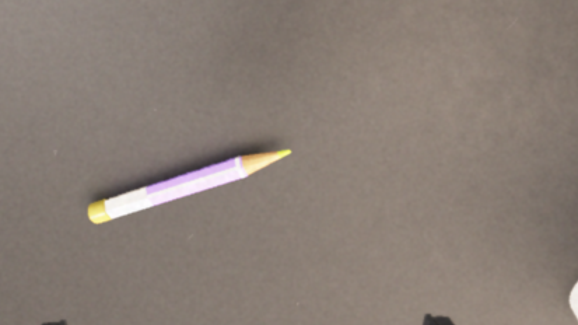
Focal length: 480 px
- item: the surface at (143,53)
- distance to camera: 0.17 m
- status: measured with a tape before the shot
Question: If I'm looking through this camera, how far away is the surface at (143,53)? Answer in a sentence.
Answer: Measured from the camera, the surface at (143,53) is 0.17 m away.

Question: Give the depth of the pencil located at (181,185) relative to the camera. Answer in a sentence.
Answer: Measured from the camera, the pencil located at (181,185) is 0.203 m away.

